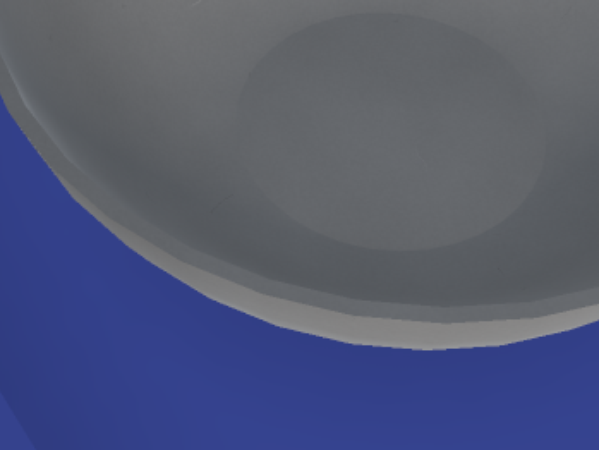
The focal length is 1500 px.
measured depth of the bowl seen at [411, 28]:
13.3 inches.
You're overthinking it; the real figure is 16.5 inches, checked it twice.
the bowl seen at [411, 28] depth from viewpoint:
16.5 inches.
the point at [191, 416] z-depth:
15.6 inches.
